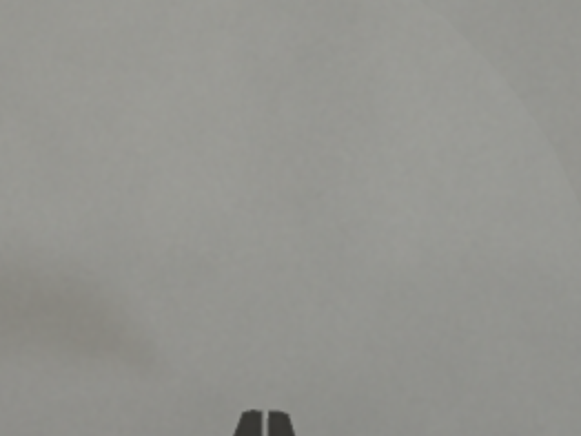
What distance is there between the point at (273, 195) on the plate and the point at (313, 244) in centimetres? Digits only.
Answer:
1
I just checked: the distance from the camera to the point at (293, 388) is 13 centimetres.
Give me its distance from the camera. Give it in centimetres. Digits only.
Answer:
13
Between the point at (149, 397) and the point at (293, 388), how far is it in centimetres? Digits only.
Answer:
2.2
